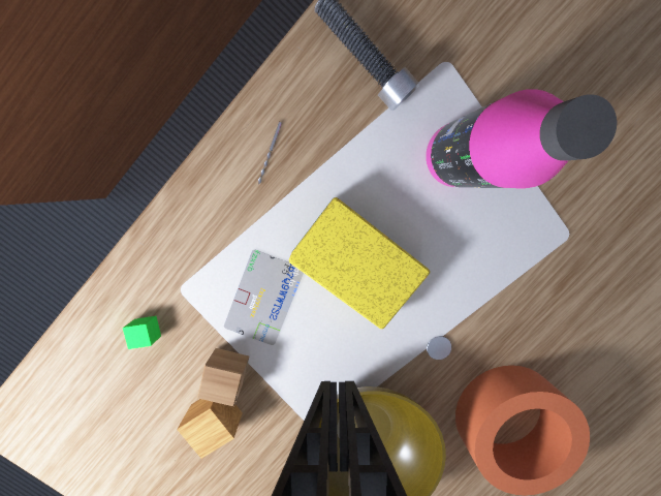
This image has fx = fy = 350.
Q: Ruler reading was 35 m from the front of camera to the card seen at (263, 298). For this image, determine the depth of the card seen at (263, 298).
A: I think there's been a mix-up: it looks like 34.6 centimeters, not 35 m.
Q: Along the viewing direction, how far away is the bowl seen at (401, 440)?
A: 37.2 centimeters
